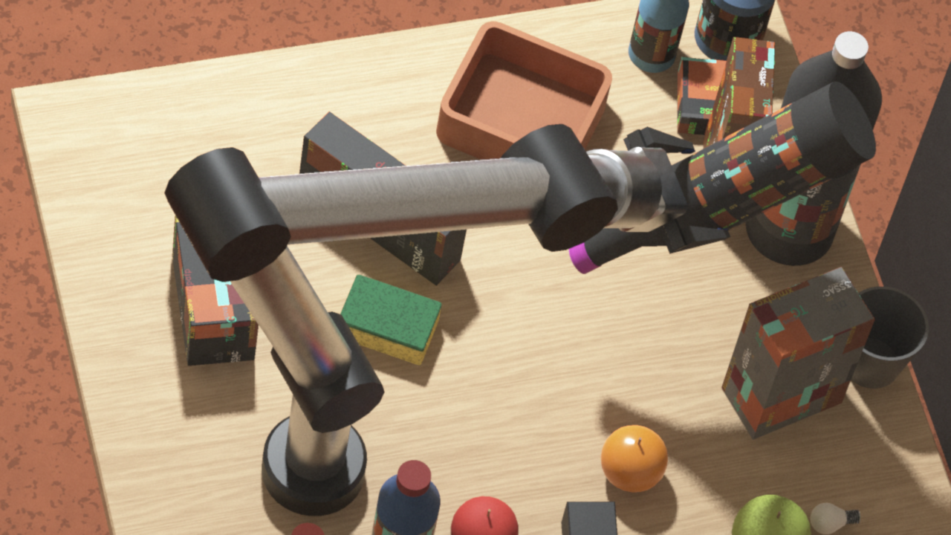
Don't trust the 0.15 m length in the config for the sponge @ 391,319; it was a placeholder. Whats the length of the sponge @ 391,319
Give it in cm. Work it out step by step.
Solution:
Depth ≈ 343.1 cm
Opposite edges: (344, 304), (432, 334)
Size in the image = √((432 - 344)² + (334 - 304)²) = 93 px
Focal length ≈ 3660 px
Real size = depth × size in the image / focal length = 343.1 × 93 / 3660 = 8.7 cm
